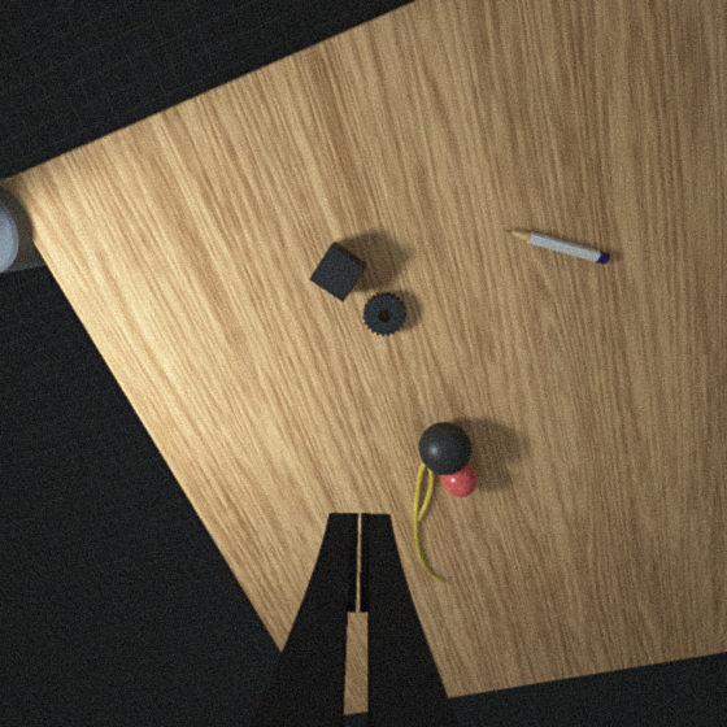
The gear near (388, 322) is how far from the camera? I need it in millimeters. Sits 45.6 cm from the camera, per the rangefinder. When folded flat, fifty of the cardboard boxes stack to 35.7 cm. 456 millimetres
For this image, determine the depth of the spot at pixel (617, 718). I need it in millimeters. around 2309 millimetres
